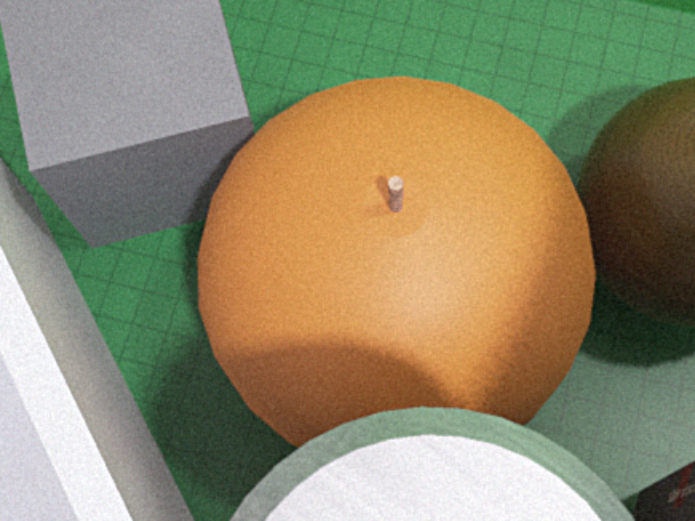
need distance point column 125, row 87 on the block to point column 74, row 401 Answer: Measured in 3D, the distance from point column 125, row 87 on the block to point column 74, row 401 is 8 centimeters.
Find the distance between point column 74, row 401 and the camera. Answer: Relative to the camera, point column 74, row 401 sits at a depth of 18 centimeters.
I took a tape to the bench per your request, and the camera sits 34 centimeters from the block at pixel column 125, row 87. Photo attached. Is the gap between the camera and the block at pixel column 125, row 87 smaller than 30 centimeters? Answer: nope
